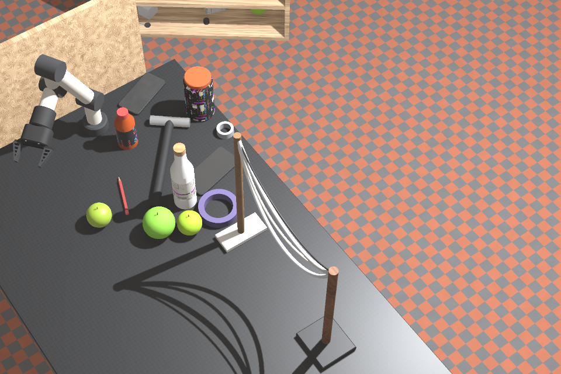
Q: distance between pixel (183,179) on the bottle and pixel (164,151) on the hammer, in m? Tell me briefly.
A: About 0.21 m.
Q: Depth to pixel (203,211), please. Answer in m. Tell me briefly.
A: The depth is 2.61 m.
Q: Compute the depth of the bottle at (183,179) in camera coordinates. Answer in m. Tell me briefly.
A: The depth is 2.53 m.
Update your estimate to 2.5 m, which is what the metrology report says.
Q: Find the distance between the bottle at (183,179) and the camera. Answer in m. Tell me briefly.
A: Using the given value, 2.5 m.
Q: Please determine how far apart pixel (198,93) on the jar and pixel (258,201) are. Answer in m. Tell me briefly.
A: I get 0.48 m.
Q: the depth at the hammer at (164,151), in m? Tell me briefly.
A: 2.69 m.
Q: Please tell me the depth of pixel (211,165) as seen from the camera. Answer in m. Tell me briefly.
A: The depth is 2.68 m.
